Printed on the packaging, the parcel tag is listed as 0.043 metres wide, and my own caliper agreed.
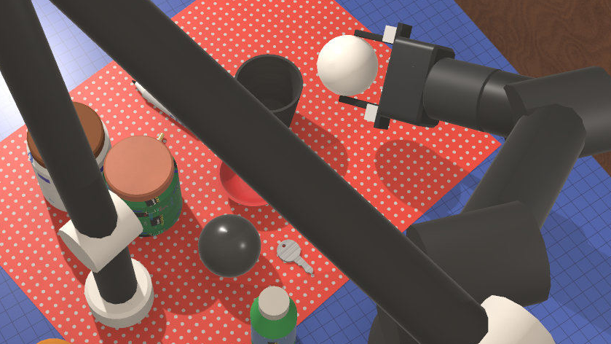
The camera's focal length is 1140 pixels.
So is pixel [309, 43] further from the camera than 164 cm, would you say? nope
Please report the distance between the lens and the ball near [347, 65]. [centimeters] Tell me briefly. Roughly 119.3 cm.
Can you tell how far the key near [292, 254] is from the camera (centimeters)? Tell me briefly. About 123.1 cm from the camera.
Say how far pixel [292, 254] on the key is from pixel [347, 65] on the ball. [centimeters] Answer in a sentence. It comes to 21.3 cm.
